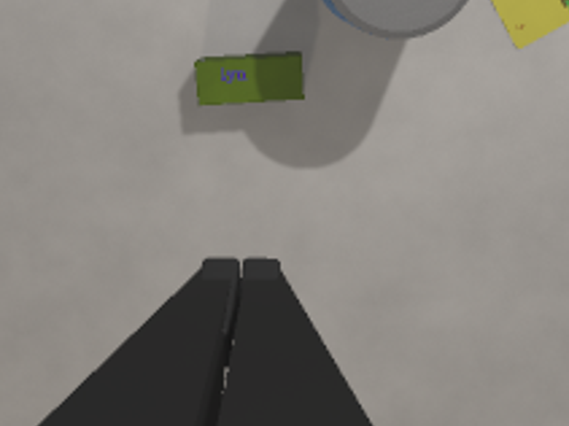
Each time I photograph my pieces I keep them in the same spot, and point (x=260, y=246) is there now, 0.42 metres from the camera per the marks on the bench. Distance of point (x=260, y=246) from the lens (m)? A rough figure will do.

0.42

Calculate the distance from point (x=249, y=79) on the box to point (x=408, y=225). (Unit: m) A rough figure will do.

0.14

